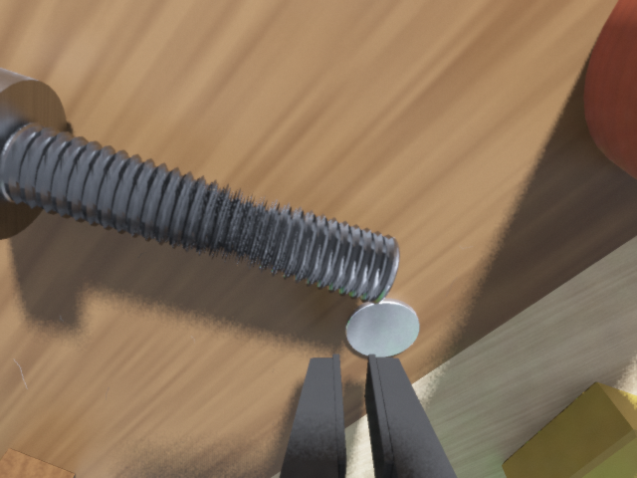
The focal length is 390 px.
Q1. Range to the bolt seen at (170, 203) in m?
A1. 0.07 metres.

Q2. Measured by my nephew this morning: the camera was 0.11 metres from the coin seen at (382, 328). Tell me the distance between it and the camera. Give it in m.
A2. 0.11 metres.

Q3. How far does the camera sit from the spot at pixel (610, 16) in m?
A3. 0.07 metres.

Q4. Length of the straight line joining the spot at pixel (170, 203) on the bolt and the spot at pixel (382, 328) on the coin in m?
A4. 0.07 metres.

